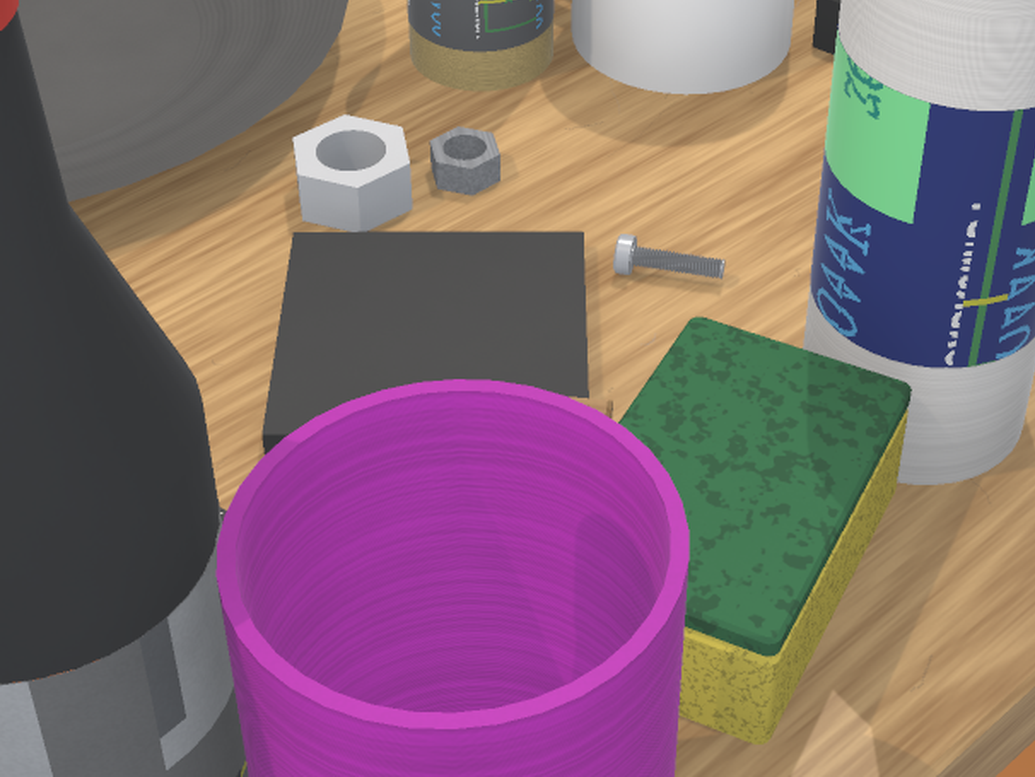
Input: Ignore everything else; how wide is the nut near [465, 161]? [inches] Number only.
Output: 0.8
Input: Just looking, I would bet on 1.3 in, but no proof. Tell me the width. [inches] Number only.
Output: 0.8
